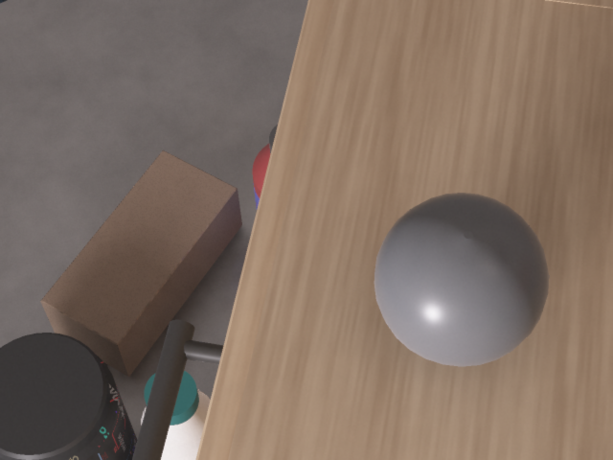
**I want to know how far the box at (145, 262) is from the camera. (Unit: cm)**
Maybe 84.1 centimeters.

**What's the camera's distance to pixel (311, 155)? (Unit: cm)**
It's 46.5 centimeters away.

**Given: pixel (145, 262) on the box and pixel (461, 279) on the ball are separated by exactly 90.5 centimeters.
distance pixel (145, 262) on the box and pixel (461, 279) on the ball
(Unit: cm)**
Using the given value, 90.5 centimeters.

